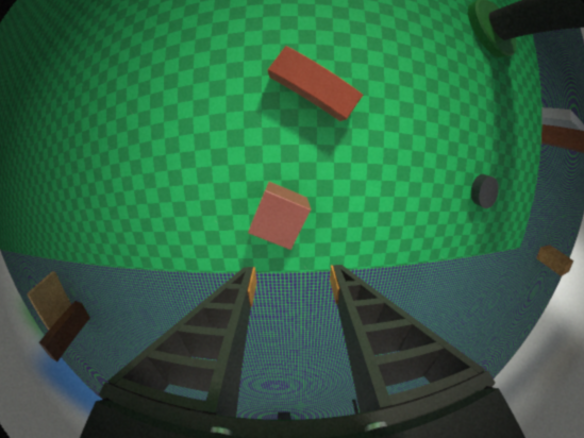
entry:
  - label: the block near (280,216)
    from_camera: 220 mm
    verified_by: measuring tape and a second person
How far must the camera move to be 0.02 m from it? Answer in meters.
0.2 m.
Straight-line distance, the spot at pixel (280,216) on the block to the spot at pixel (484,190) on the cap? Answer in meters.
0.299 m.
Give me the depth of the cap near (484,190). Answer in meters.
0.243 m.
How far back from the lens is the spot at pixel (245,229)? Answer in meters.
0.276 m.
